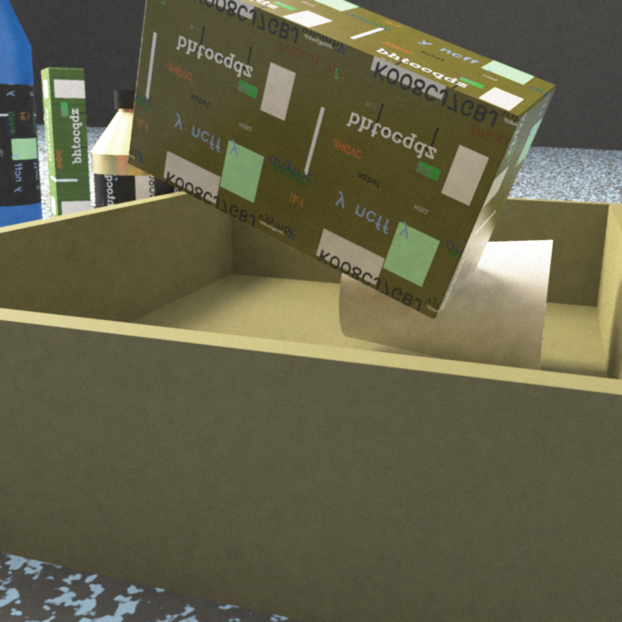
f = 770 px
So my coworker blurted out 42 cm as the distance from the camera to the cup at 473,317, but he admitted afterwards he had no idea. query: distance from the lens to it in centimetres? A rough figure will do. About 37 cm.
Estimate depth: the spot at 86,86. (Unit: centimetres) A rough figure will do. About 461 cm.
